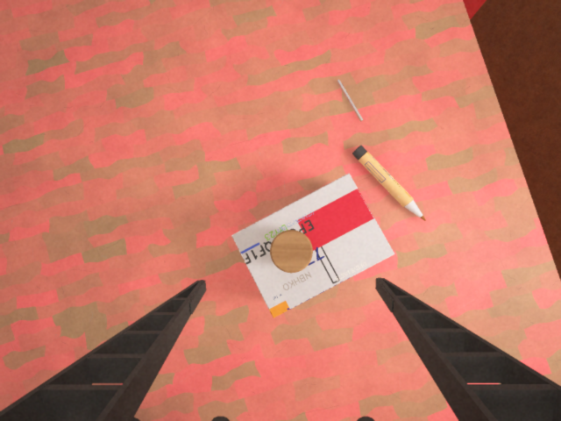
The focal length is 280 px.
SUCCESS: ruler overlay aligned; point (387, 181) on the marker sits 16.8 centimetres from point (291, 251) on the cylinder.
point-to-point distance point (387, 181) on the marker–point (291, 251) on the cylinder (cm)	16.8
